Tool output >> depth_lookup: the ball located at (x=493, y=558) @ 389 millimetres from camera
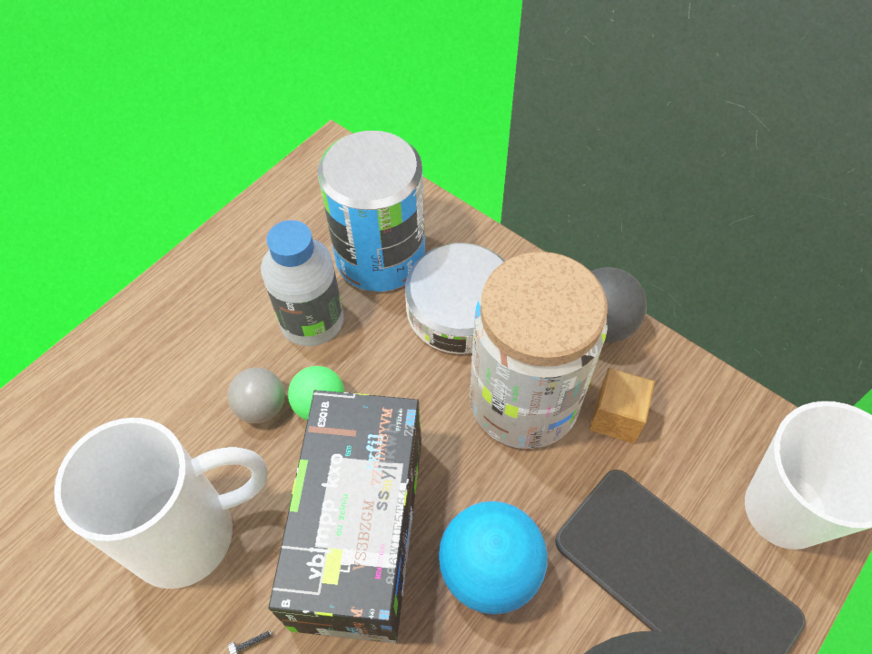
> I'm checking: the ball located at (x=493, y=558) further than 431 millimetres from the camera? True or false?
False.
